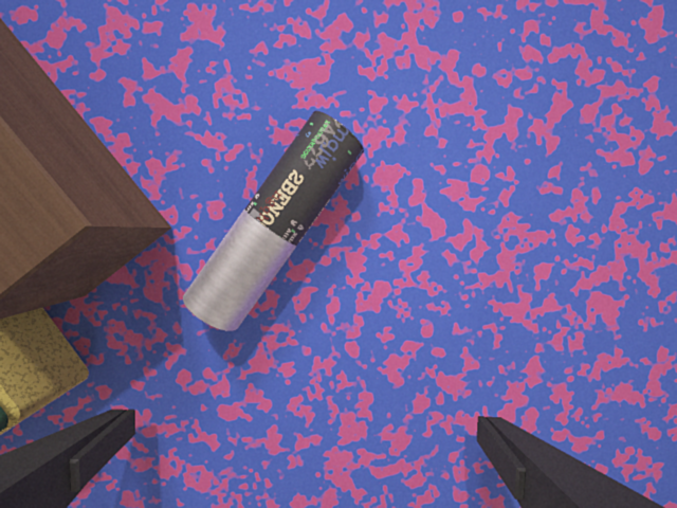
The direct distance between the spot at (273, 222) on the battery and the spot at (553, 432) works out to 11.7 cm.
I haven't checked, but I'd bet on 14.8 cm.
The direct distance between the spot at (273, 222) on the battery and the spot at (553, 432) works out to 11.7 cm.
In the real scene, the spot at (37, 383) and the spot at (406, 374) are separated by 10.7 cm, point to point.
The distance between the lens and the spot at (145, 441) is 11.1 cm.
